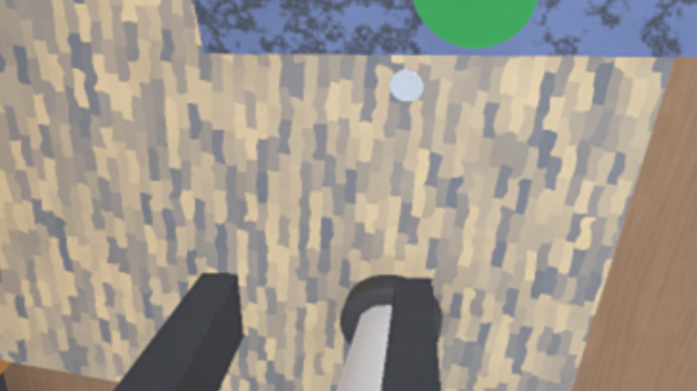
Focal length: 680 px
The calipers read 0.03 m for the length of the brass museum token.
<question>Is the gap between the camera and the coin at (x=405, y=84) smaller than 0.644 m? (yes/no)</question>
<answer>Yes.</answer>
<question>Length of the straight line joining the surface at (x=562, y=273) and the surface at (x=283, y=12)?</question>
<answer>0.31 m.</answer>
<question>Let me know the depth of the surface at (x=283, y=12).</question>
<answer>0.494 m.</answer>
